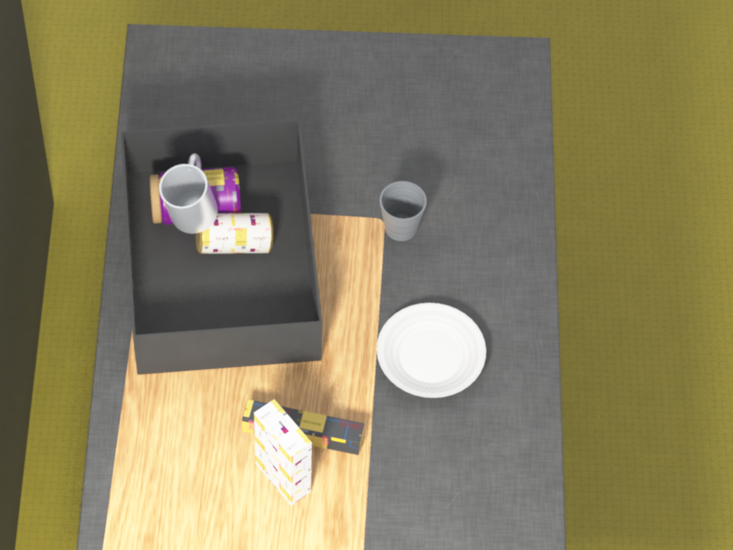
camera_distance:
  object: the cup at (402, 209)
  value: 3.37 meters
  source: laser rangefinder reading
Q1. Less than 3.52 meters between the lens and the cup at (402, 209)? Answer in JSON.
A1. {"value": true}

